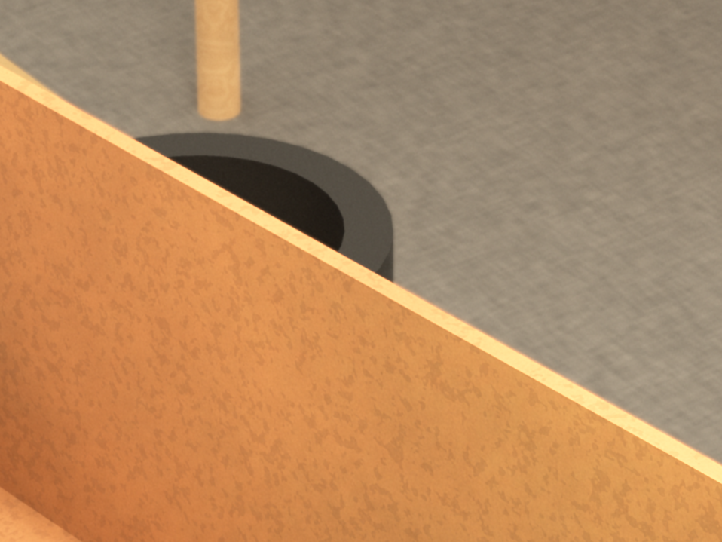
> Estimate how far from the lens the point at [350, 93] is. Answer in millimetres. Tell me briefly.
That's 2456 millimeters.
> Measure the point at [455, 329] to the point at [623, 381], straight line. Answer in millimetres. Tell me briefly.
Just about 1417 millimeters.
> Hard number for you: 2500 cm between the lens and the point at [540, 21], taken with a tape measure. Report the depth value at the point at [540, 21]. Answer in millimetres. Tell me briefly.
It looks closer to 2545 millimeters, so I'd double-check that 2500 cm.
